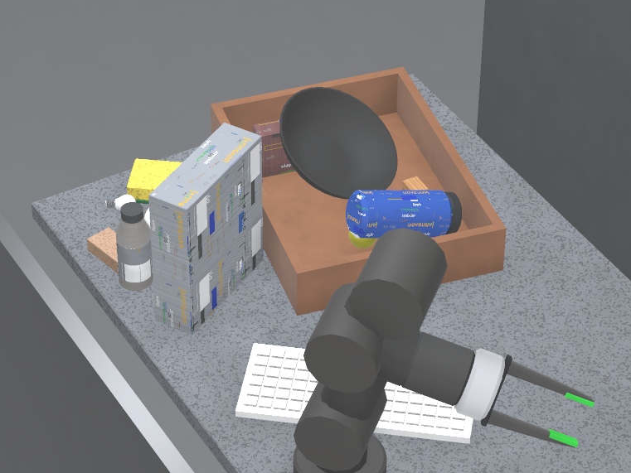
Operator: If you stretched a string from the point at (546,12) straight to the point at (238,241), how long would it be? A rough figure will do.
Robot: 2 feet
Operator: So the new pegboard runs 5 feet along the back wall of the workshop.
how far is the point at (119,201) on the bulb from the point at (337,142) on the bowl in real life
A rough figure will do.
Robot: 1 foot
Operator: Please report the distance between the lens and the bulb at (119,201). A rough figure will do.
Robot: 10 feet
